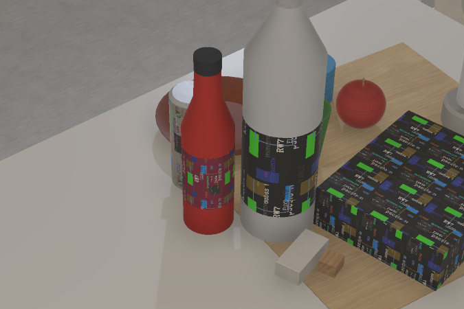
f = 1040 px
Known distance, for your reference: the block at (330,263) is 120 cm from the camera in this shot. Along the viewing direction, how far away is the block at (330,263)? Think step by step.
Distance from the camera = 120.0 cm (from the question)
No estimate is needed, so the answer is 120.0 cm.
